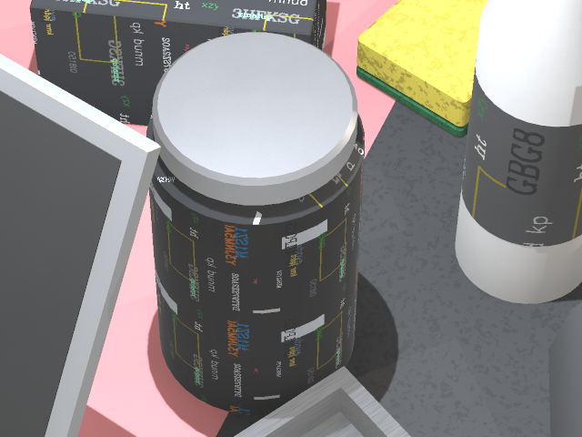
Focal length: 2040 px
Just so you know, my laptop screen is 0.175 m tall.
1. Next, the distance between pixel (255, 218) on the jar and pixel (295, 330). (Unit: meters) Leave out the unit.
0.072
